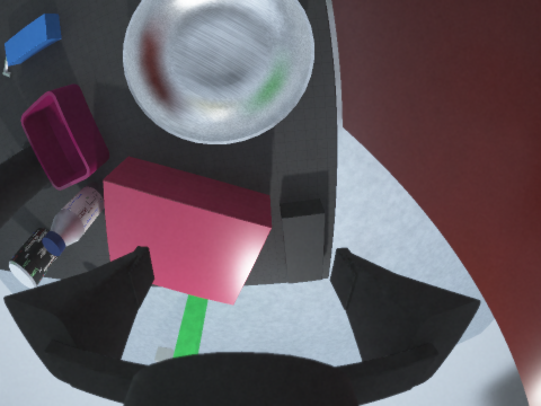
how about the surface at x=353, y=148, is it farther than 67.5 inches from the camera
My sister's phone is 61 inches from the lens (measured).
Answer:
No.
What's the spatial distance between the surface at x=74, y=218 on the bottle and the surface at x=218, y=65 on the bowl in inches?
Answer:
9.7
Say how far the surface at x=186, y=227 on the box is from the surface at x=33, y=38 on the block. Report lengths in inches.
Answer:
12.5
